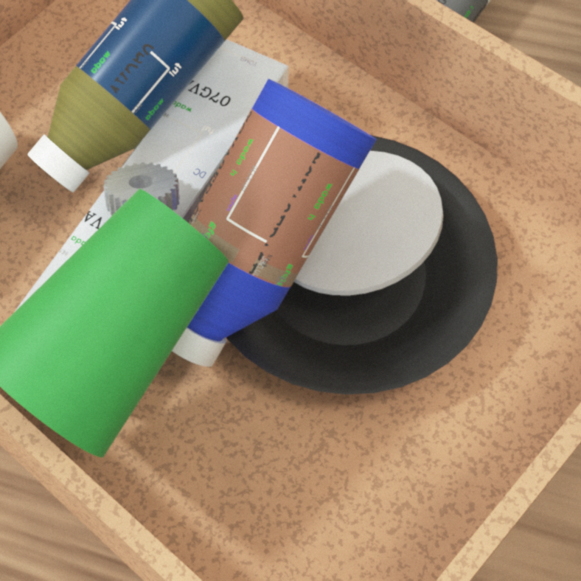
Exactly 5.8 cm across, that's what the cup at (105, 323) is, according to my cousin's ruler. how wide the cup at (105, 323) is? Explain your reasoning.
Physical size = 5.8 cm, as given
Answer: 5.8 cm
